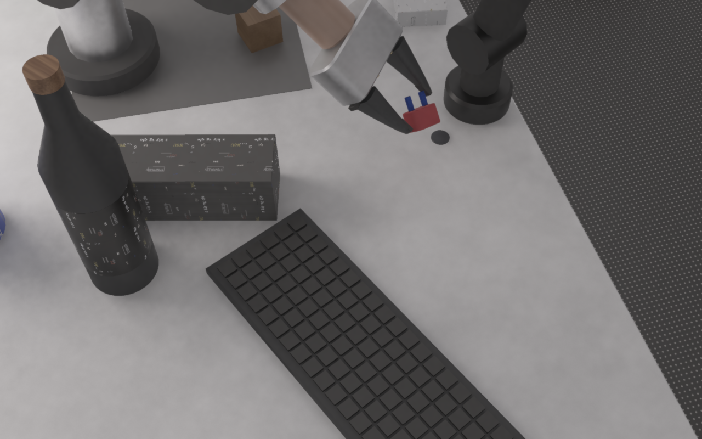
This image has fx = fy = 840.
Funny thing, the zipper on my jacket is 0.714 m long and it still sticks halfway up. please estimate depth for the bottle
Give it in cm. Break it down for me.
Real size ≈ 7.5 cm
Opposite edges: (48, 192), (122, 156)
Size in the image = √((122 - 48)² + (192 - 156)²) = 82 px
Distance = focal length × real size / size in the image = 840 × 7.5 / 82 = 76.8 cm
